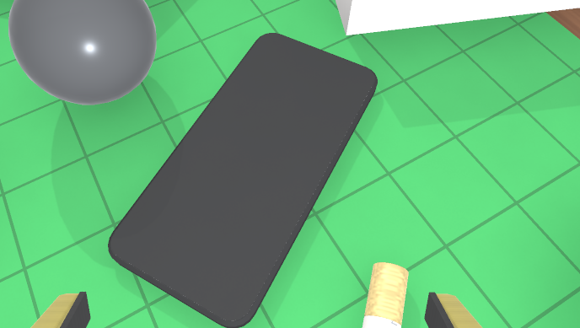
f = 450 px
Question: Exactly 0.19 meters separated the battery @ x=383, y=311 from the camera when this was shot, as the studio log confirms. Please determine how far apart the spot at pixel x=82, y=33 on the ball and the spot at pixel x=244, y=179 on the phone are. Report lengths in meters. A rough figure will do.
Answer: 0.1 meters

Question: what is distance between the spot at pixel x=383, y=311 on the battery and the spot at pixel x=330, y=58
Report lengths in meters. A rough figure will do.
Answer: 0.14 meters

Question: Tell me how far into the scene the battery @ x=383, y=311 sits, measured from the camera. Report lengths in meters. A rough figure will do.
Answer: 0.19 meters

